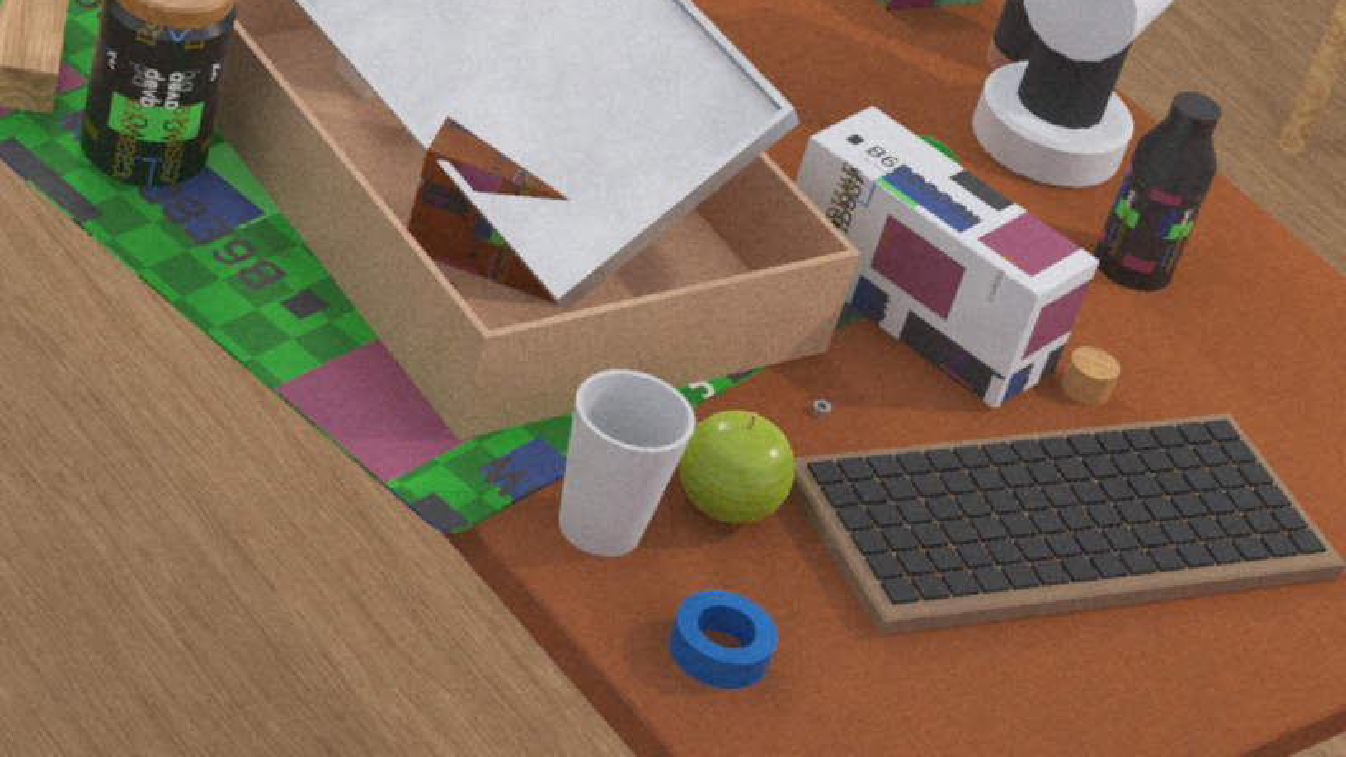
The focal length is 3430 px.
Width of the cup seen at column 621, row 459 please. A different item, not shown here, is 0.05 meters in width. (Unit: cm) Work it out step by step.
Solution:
Distance ≈ 183.0 cm
Endpoints: (567, 456), (672, 471)
Size in the image = sqrt((672 - 567)^2 + (471 - 456)^2) = 106 px
Real size = distance * size in the image / focal length = 183.0 * 106 / 3430 = 5.7 cm
